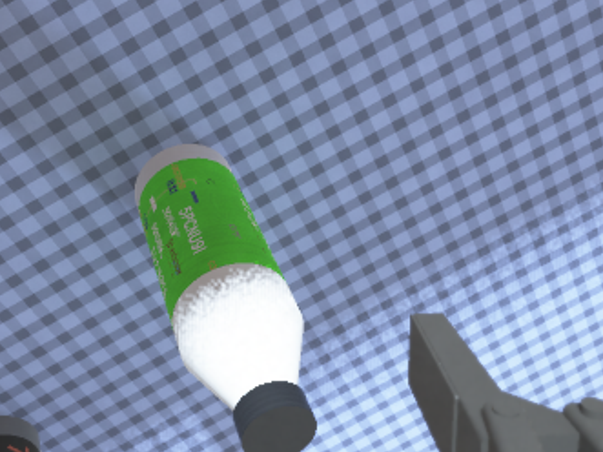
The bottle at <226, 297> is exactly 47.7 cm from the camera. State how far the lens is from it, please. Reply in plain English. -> The bottle at <226, 297> has a depth from the camera of 47.7 cm.
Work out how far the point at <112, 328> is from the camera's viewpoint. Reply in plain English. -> Measured from the camera, the point at <112, 328> is 68 cm away.
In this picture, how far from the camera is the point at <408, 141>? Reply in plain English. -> The point at <408, 141> has a depth from the camera of 66.6 cm.
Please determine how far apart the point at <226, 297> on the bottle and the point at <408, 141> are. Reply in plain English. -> The segment joining the point at <226, 297> on the bottle and the point at <408, 141> has a length of 24.9 cm.
